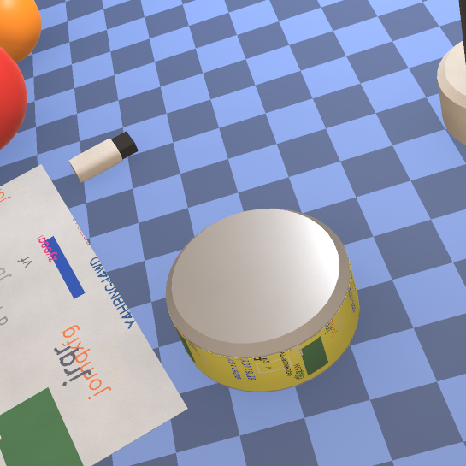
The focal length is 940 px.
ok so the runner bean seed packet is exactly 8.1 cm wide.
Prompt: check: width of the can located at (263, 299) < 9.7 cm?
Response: yes

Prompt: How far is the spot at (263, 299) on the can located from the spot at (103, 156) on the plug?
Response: ~17.3 cm

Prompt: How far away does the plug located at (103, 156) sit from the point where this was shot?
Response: ~55.6 cm

